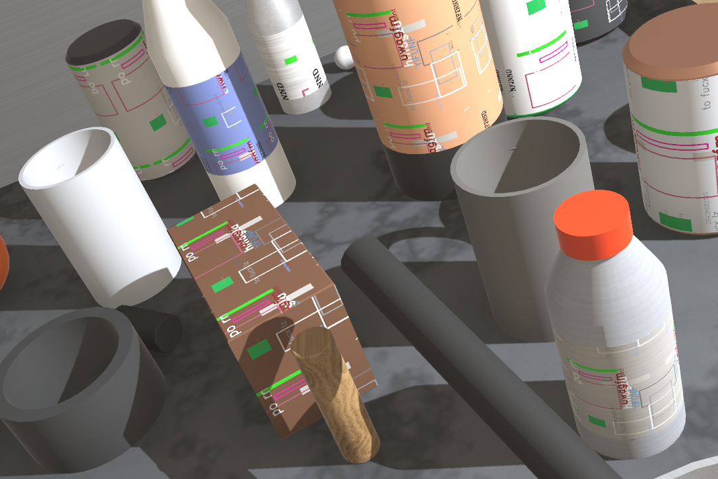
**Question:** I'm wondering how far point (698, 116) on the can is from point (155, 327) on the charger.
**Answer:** Measured in 3D, the distance from point (155, 327) on the charger to point (698, 116) on the can is 346 mm.

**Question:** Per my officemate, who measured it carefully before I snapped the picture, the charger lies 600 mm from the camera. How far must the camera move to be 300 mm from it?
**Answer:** Going by the figure you gave, it's 300 mm.

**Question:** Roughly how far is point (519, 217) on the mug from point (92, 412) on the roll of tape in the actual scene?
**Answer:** The Euclidean distance from point (519, 217) on the mug to point (92, 412) on the roll of tape measures 262 mm.

